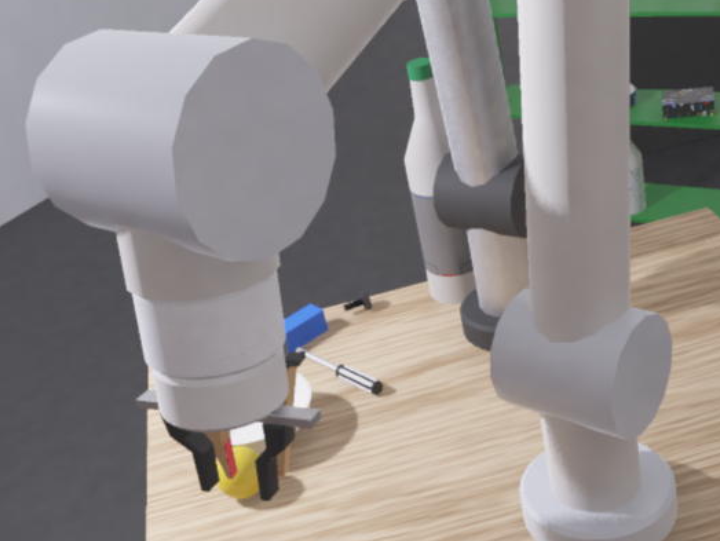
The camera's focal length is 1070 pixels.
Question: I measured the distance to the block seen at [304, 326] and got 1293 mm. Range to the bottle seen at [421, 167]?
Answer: It's 1229 mm away.

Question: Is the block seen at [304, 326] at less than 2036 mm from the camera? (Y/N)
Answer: Y

